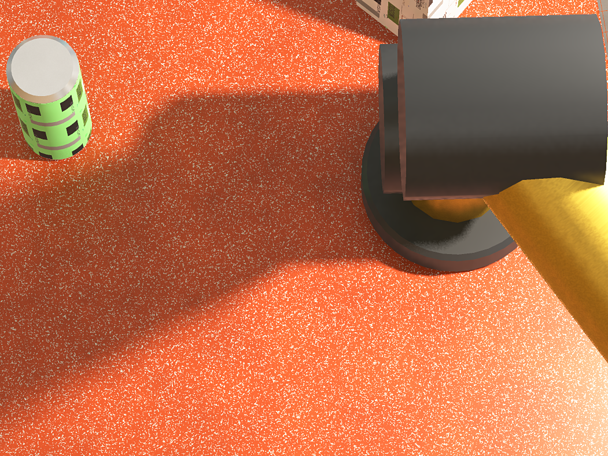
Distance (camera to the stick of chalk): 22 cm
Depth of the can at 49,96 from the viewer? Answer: Roughly 206 cm.
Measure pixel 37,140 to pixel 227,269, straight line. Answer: approx 17 cm
